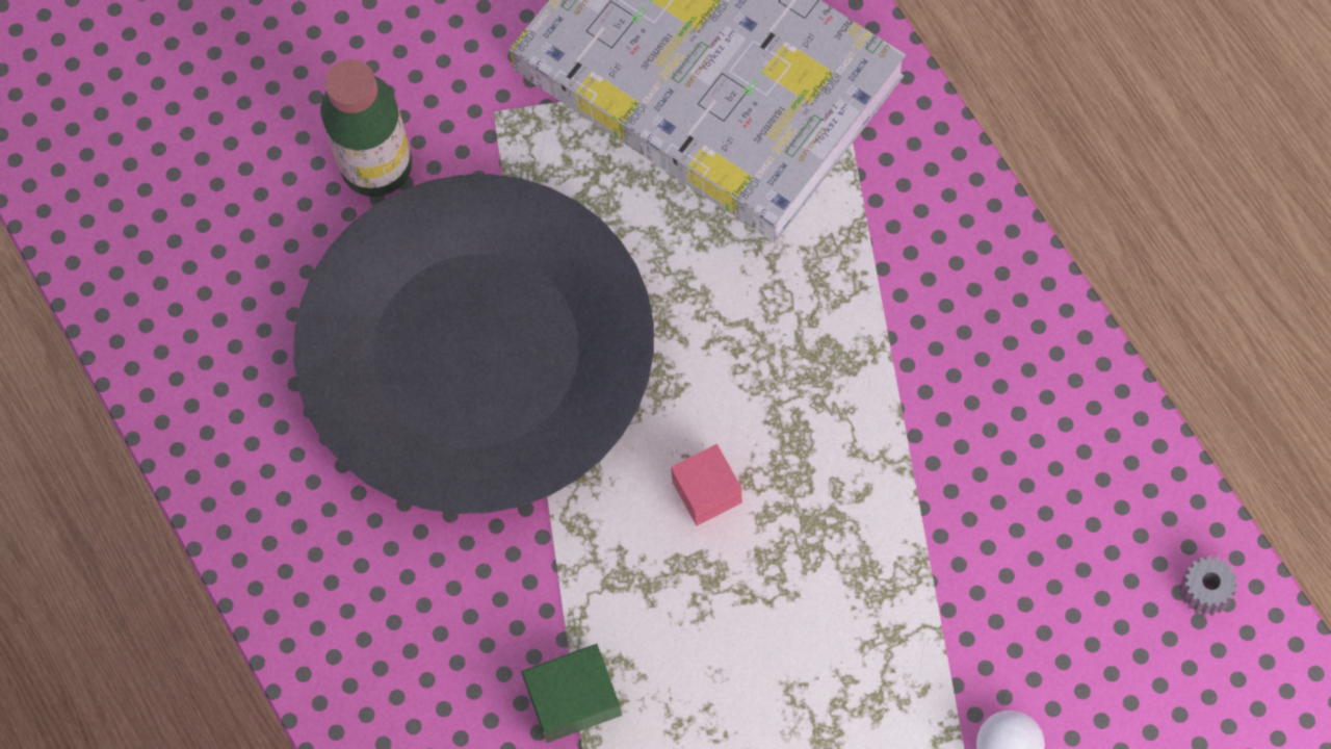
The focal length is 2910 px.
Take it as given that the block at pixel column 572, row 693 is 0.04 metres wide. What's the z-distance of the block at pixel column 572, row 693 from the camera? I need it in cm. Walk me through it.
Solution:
Physical span = 4.0 cm (given)
Edges: (534, 707), (609, 679)
Apparent span = √((609 − 534)² + (707 − 679)²) = 80 px
Distance from the camera = focal length × physical span ÷ apparent span = 2910 × 4.0 ÷ 80 = 145.5 cm
